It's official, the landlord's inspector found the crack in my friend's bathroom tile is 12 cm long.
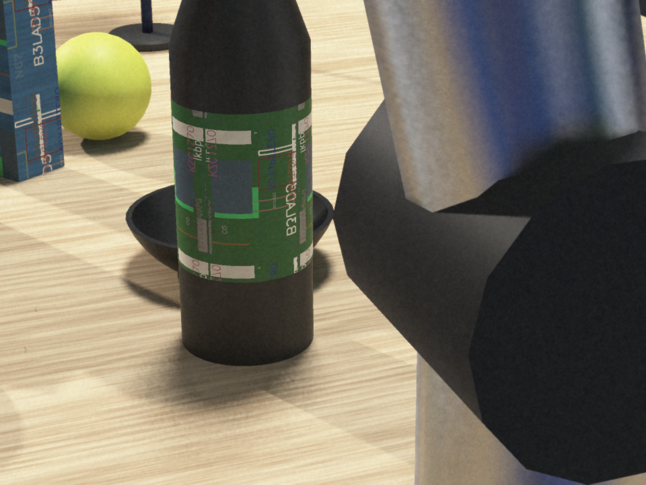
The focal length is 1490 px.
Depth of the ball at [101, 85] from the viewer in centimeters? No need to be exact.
90
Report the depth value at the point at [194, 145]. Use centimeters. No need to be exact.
62
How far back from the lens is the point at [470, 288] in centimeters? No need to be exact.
33
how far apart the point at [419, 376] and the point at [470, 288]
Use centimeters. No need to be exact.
7
